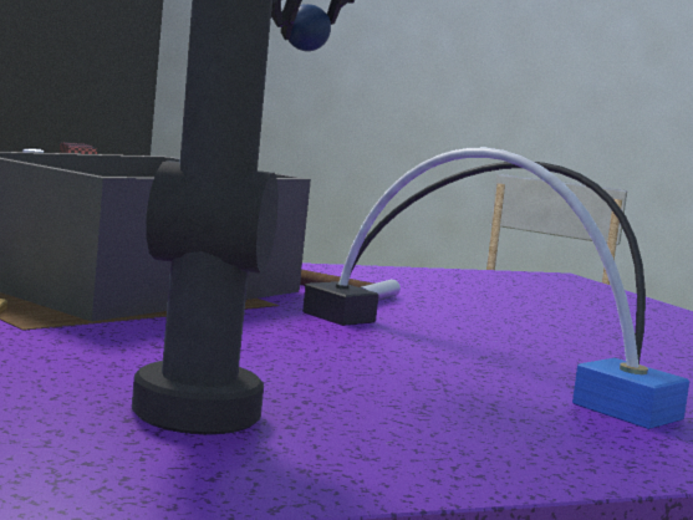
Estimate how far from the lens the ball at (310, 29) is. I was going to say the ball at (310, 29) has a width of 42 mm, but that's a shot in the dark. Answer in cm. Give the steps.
True span ≈ 4.5 cm
Edges: (294, 23), (329, 35)
Apparent span = √((329 − 294)² + (35 − 23)²) = 37 px
Focal length ≈ 1000 px
Distance from the camera = focal length × true span / apparent span = 1000 × 4.5 / 37 = 121.6 cm
